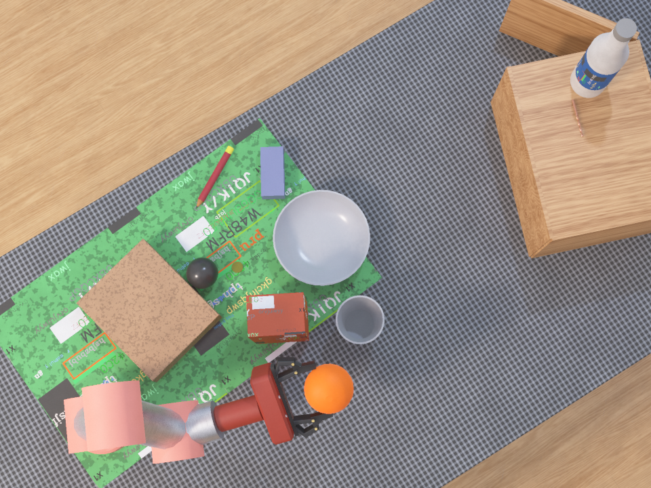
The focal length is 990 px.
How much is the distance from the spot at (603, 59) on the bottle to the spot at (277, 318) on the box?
About 0.65 m.

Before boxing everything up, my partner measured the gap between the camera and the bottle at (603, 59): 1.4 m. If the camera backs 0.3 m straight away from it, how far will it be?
1.7 m.

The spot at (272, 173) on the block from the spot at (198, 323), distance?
About 0.28 m.

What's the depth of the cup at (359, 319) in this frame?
About 1.67 m.

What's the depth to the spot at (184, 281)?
About 1.64 m.

